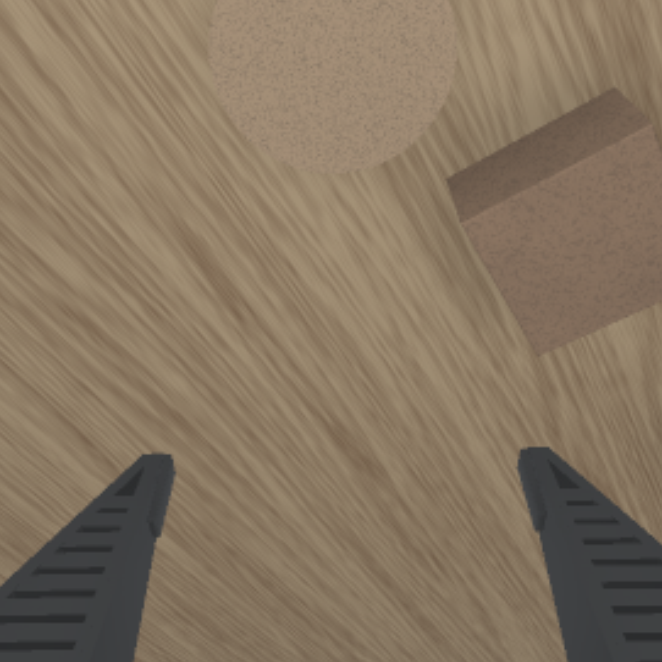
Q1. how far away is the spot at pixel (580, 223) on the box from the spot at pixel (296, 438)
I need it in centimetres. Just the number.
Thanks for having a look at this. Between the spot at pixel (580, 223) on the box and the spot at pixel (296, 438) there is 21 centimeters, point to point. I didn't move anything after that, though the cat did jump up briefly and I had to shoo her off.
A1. 21

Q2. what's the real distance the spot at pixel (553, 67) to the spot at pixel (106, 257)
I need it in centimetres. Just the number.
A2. 22

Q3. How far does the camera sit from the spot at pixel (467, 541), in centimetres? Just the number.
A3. 48

